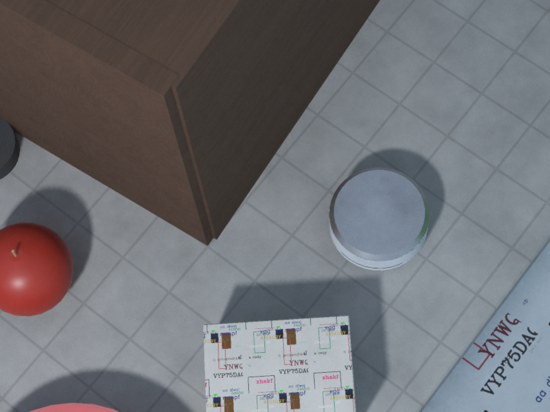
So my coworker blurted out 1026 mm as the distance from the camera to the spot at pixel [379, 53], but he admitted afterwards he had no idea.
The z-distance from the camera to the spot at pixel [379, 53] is 1208 mm.
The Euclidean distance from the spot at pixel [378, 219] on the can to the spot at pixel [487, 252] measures 102 mm.
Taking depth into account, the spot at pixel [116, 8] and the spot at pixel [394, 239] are 339 mm apart.
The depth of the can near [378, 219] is 1113 mm.
